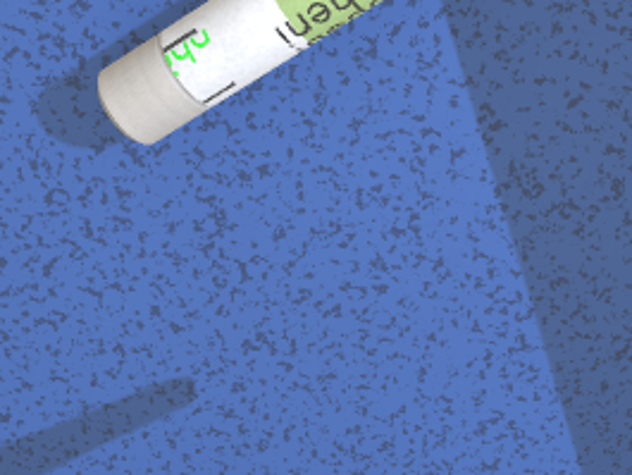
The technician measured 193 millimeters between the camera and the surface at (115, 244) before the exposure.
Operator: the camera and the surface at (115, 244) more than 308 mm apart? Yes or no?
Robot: no
